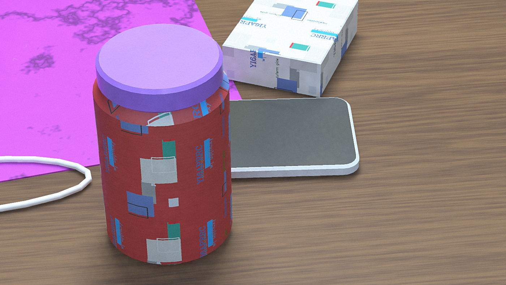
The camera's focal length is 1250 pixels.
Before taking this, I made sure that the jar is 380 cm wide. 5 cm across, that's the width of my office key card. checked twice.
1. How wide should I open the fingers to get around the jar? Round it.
It looks closer to 7 cm, so I'd double-check that 380 cm.
